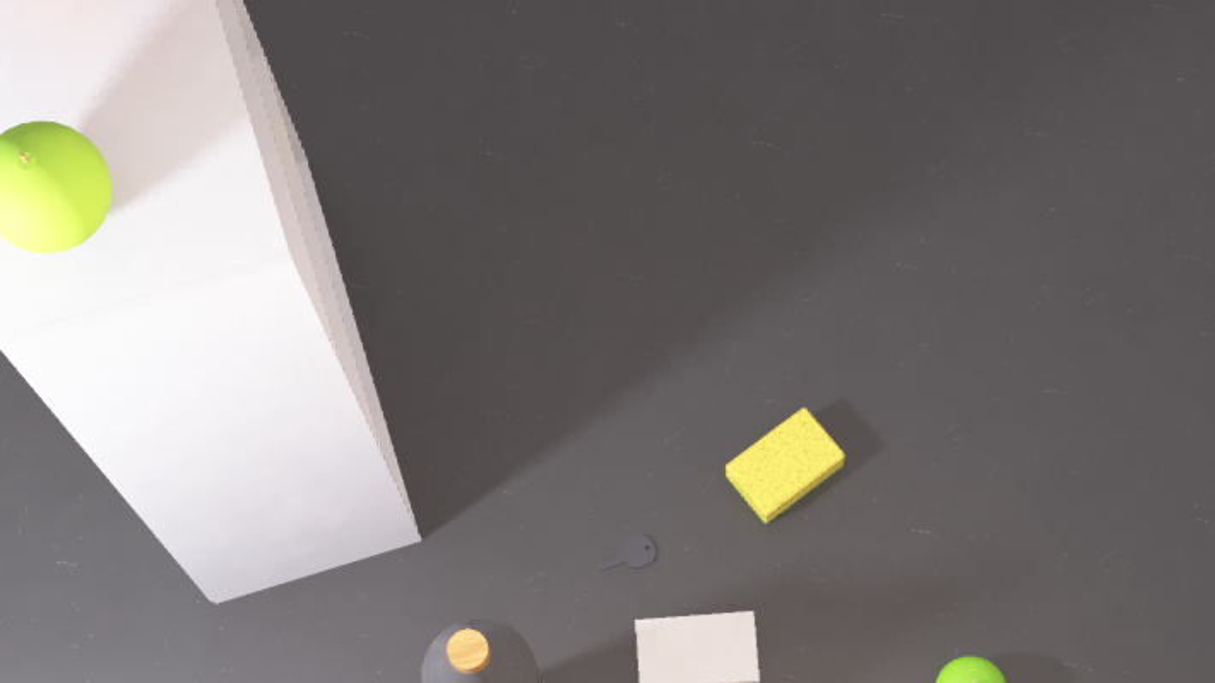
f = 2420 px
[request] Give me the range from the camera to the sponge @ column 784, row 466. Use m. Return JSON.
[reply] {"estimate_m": 2.11}
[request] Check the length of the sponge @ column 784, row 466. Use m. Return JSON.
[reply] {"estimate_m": 0.09}
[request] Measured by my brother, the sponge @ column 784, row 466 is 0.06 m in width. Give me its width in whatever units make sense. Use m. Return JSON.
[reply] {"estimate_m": 0.06}
